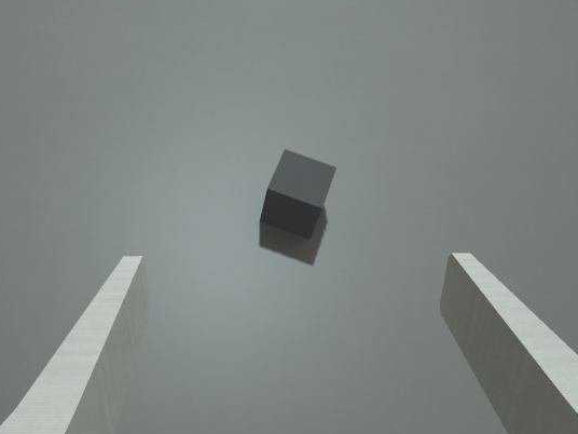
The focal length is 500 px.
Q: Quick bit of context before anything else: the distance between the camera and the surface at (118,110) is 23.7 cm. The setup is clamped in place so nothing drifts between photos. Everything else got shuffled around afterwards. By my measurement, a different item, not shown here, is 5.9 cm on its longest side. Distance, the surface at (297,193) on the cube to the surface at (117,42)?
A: 14.2 cm
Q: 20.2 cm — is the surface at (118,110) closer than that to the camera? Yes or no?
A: no
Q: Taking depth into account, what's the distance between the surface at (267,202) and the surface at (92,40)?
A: 14.1 cm
